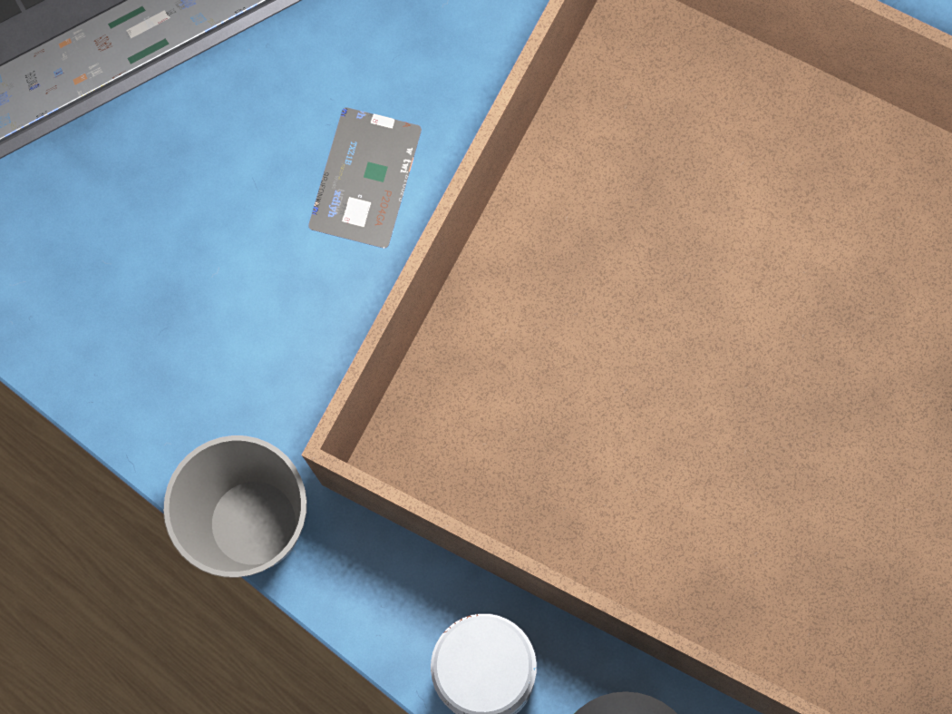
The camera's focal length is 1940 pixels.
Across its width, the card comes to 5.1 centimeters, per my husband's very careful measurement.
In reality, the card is 5.1 centimeters wide.
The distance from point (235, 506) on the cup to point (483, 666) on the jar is 21 centimeters.
